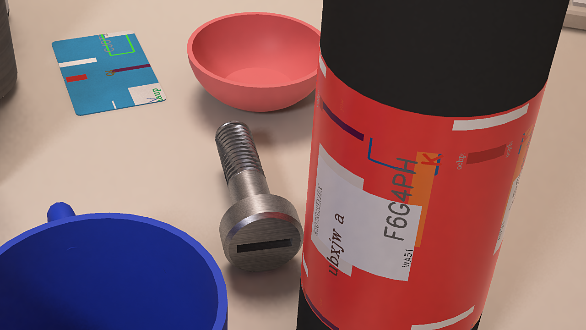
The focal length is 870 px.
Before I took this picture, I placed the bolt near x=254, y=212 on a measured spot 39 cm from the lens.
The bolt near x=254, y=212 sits 39 cm from the camera.
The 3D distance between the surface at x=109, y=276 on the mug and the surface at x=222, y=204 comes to 12.5 cm.
